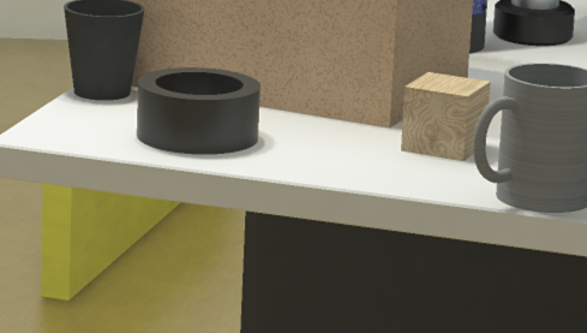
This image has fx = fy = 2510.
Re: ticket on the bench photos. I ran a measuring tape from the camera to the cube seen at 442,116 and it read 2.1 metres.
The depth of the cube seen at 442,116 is 2.1 metres.
